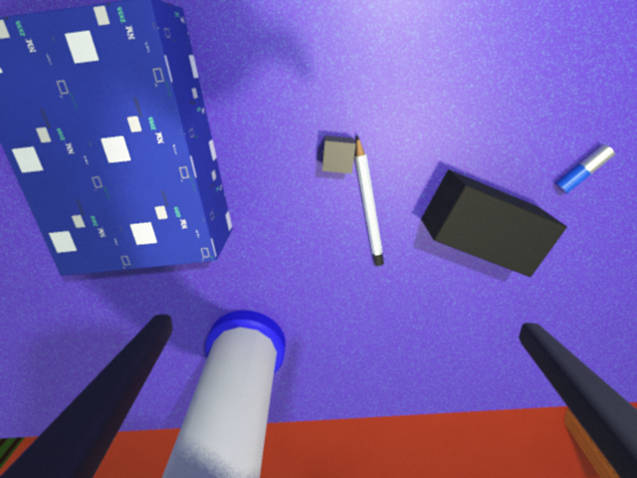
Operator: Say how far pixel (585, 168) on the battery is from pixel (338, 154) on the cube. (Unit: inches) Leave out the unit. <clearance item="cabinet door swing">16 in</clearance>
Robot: 8.9
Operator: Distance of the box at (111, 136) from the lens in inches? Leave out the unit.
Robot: 11.6
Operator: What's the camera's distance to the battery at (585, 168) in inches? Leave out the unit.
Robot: 14
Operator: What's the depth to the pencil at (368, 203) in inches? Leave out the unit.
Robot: 14.8
